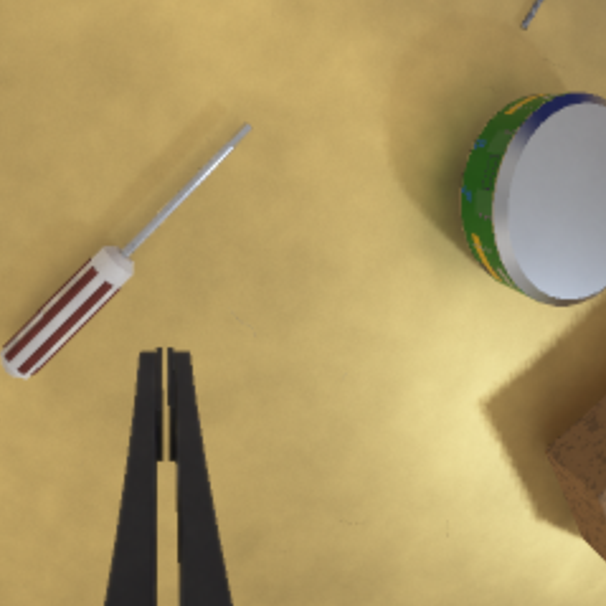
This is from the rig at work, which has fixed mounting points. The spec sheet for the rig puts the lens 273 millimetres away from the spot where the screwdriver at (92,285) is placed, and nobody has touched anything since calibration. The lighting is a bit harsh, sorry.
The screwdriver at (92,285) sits 273 millimetres from the camera.
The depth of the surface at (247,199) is 298 millimetres.
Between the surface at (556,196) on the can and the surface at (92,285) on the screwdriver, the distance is 224 millimetres.
